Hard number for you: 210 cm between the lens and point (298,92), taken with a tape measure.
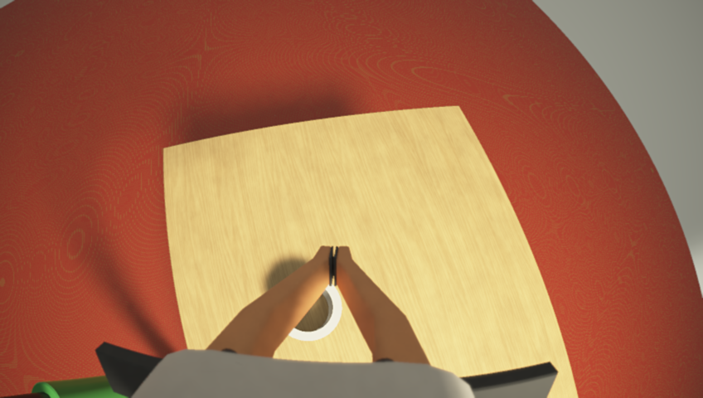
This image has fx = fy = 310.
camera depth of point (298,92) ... 210 cm.
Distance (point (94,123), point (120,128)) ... 27.8 cm.
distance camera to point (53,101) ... 164.3 cm.
